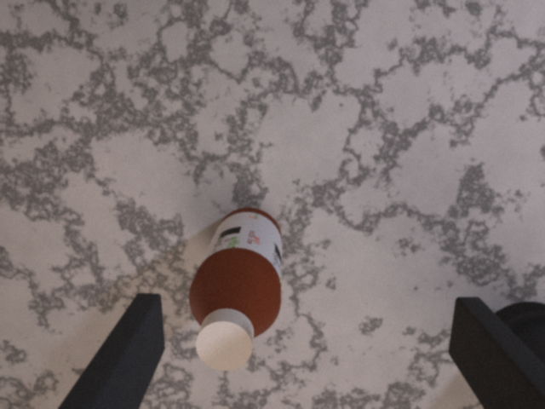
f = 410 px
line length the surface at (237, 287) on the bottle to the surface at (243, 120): 16 centimetres
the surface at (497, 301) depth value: 38.6 centimetres
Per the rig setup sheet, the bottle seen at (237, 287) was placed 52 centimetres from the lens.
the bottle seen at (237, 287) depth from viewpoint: 52 centimetres
